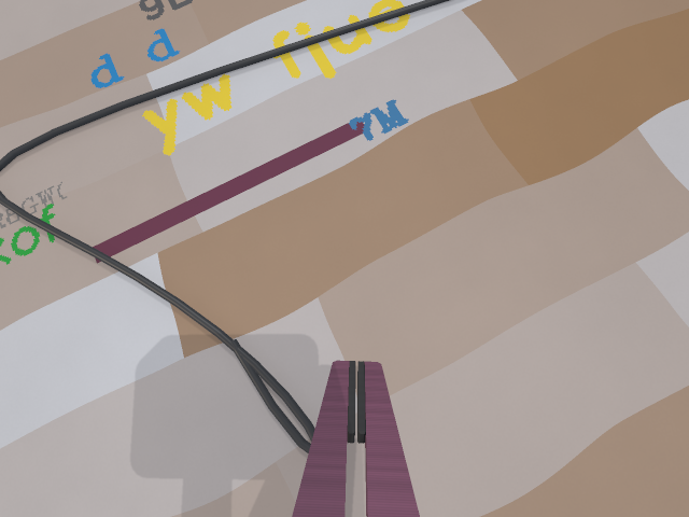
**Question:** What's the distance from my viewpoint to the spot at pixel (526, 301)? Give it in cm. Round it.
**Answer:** 14

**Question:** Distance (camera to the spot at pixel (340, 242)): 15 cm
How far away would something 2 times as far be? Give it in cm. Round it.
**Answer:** 30

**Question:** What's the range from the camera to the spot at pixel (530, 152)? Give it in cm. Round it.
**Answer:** 15

